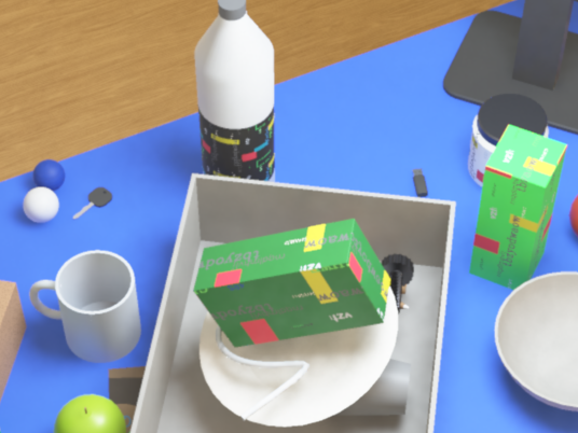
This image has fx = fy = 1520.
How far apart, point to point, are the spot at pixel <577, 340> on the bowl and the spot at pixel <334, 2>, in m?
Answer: 1.67m
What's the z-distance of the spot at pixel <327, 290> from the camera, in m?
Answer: 1.53m
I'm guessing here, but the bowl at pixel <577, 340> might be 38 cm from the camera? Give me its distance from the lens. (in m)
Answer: 1.73m
